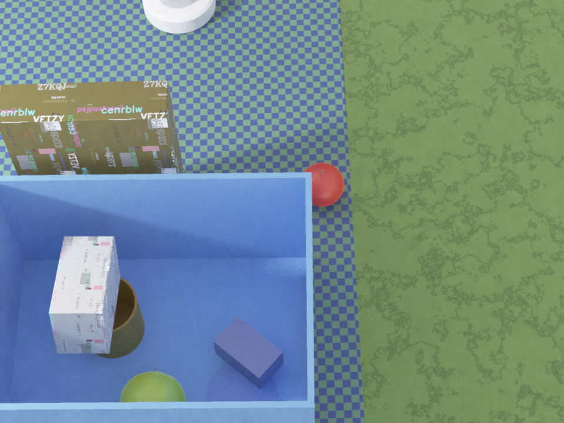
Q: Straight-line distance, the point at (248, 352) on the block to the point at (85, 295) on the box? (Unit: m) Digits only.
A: 0.24
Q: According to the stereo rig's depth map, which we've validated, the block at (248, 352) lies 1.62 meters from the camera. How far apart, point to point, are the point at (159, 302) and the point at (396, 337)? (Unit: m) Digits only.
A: 0.8
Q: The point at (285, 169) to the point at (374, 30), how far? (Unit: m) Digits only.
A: 1.01
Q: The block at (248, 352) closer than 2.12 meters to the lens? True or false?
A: True.
